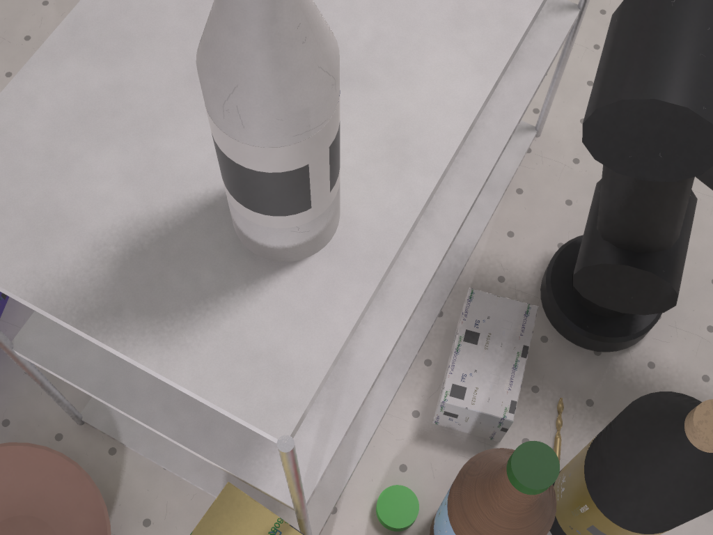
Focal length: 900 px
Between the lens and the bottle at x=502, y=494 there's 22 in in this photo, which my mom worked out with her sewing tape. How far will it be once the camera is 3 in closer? 19 in.
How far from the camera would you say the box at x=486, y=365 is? 30.2 in.
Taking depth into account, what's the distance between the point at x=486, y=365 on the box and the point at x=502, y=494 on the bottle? 8.5 in.
